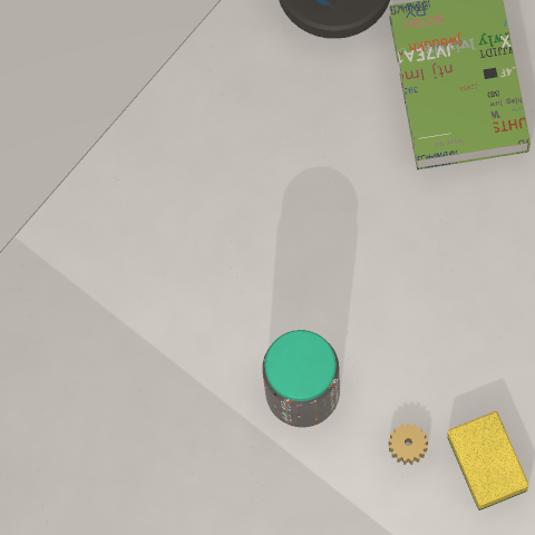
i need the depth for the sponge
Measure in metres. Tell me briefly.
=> 3.3 metres, roughly.
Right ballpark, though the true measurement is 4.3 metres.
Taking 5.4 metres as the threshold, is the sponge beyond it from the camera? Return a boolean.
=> False
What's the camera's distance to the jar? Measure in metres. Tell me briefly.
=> The depth is 4.2 metres.
